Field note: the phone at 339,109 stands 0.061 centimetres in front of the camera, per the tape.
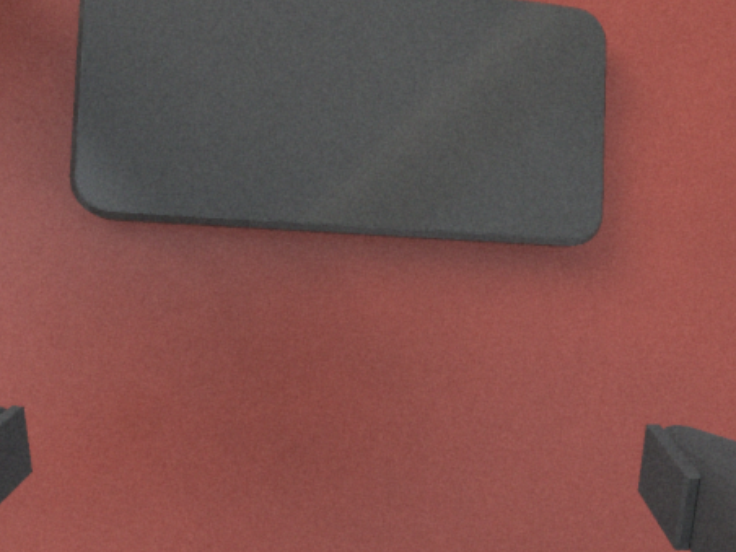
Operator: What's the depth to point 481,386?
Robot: about 18 centimetres
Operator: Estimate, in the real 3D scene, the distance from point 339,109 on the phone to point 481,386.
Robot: about 9 centimetres
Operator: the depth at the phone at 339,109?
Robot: About 17 centimetres, going by the photo. Is 0.061 centimetres a typo?
